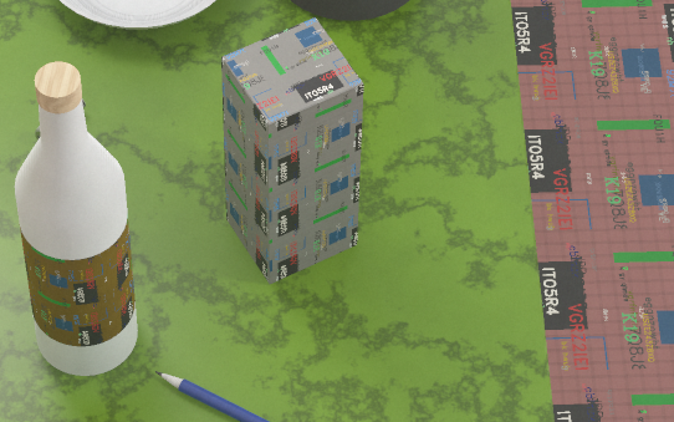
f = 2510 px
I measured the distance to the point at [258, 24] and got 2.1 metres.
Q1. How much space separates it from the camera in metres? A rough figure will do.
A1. 2.1 metres.

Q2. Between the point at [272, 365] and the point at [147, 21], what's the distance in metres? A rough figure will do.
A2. 0.3 metres.

